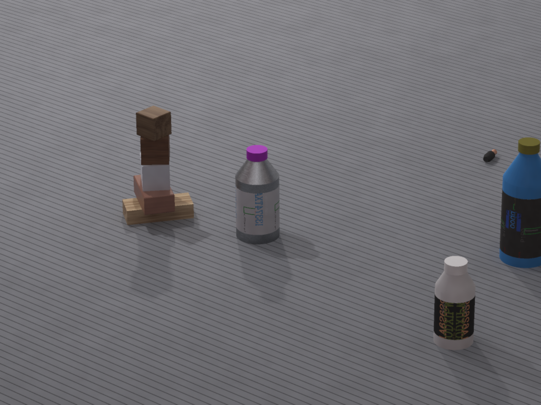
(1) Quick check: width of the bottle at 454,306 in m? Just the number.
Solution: 0.05
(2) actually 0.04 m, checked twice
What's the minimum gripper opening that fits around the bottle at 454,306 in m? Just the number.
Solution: 0.04
